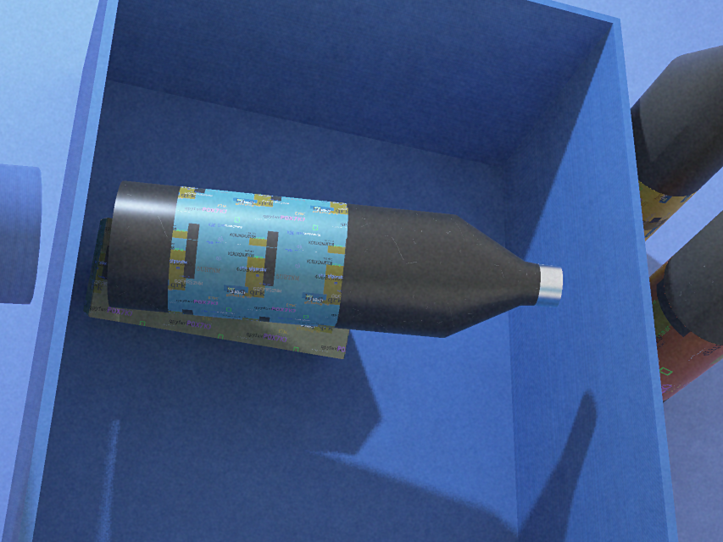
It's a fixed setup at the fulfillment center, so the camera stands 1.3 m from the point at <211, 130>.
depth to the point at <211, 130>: 1.3 m
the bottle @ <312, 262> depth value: 0.994 m
